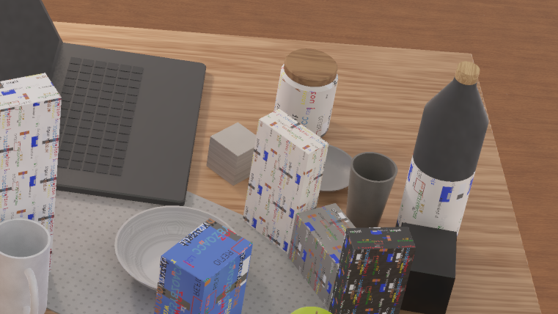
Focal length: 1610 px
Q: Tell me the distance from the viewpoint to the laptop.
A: Maybe 7.8 ft.
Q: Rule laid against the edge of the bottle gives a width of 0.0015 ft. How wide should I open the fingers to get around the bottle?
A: It looks closer to 0.3 ft, so I'd double-check that 0.0015 ft.
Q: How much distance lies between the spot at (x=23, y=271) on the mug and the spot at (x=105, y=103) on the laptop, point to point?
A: It comes to 1.5 ft.
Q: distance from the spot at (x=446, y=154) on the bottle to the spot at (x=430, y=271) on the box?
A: They're about 0.5 ft apart.
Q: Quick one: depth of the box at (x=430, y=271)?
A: Somewhere near 7 ft.
